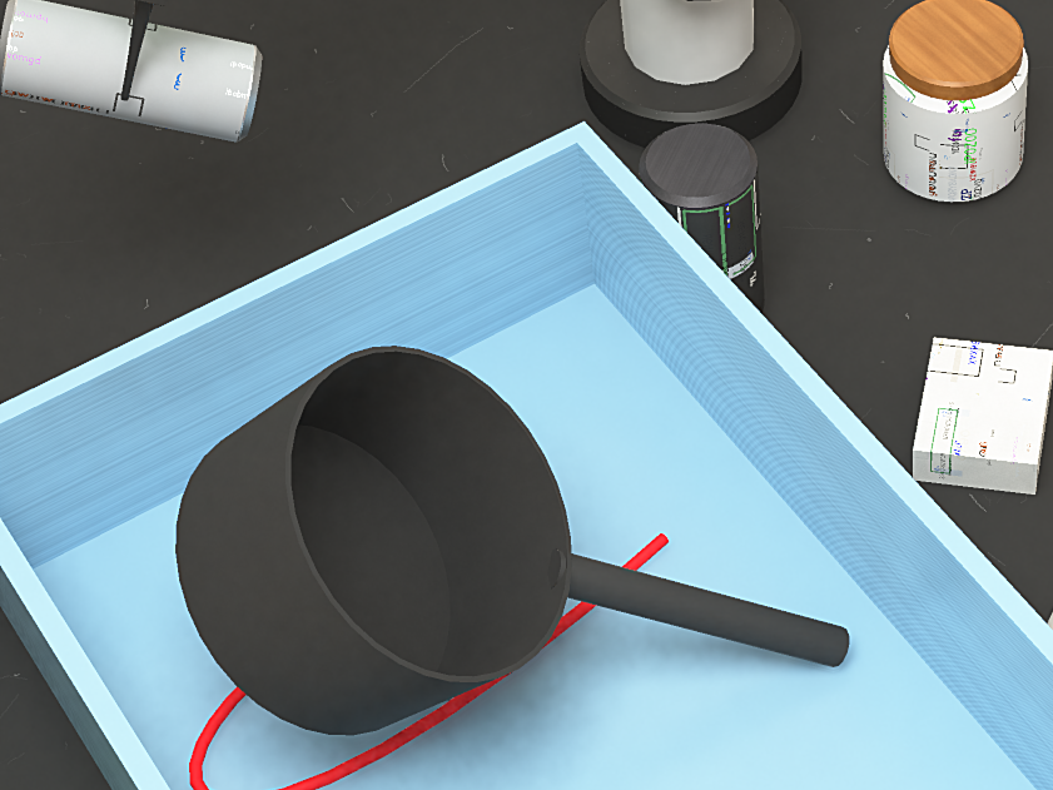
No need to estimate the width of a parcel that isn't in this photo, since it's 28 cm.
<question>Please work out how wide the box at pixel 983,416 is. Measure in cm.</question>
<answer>7 cm</answer>
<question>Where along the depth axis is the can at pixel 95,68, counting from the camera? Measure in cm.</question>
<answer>142 cm</answer>
